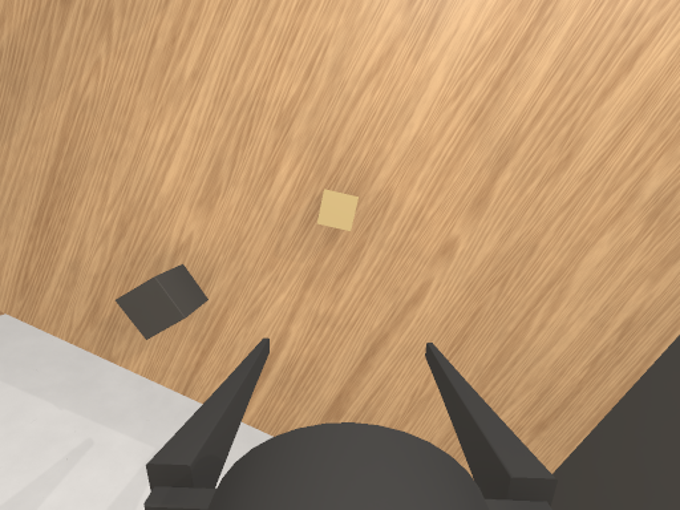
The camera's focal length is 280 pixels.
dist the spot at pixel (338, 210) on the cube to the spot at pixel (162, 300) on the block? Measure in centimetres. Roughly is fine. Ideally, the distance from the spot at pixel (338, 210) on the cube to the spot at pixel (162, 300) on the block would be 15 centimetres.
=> 17 centimetres
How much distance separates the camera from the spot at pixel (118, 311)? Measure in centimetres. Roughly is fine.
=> 29 centimetres
